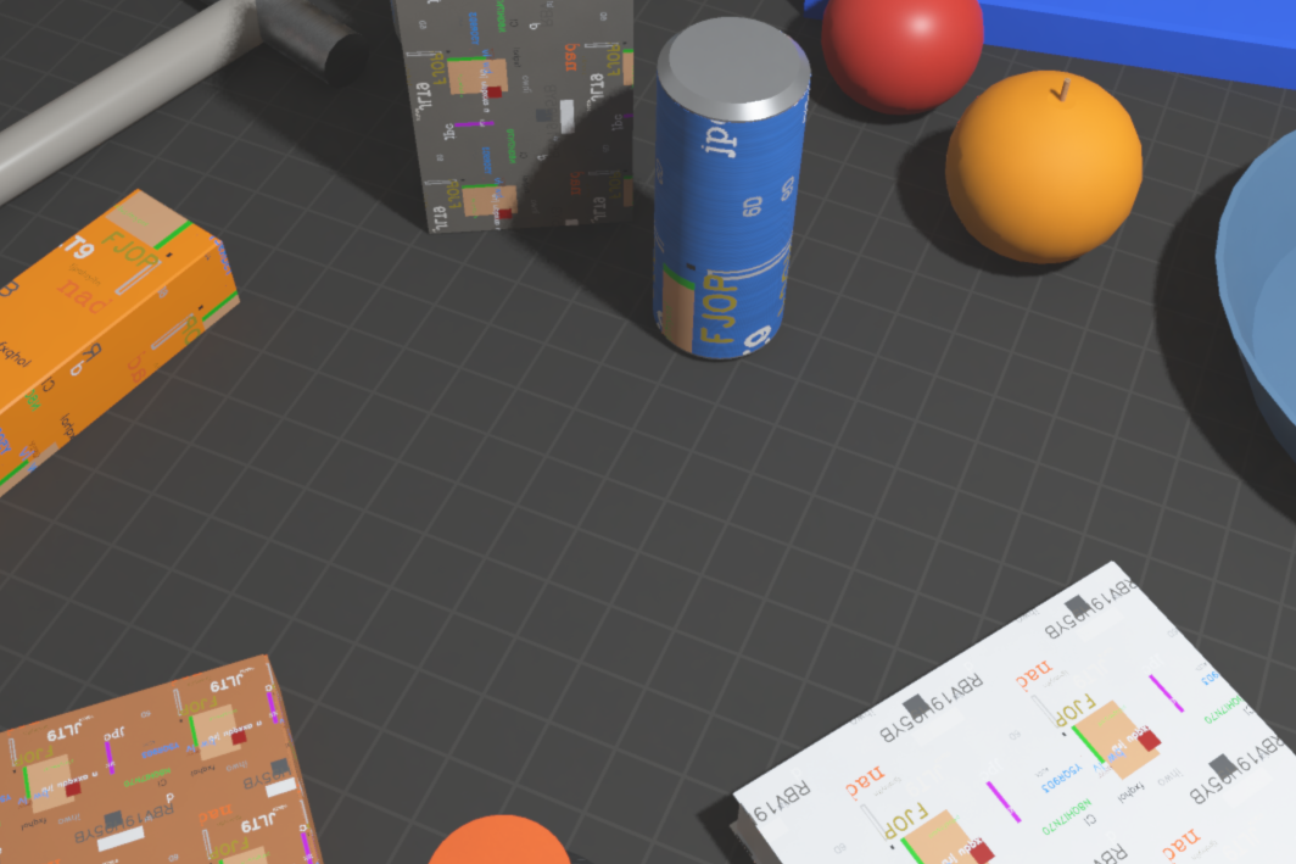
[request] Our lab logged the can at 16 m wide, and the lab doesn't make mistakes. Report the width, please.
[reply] About 0.051 m, going by the photo. Is 16 m a typo?
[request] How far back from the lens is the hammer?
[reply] 0.7 m.
